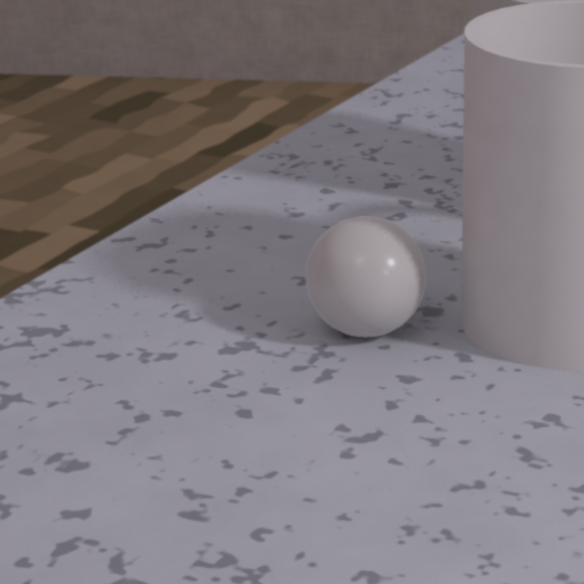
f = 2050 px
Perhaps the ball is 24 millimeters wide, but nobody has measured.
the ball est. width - 39 millimeters.
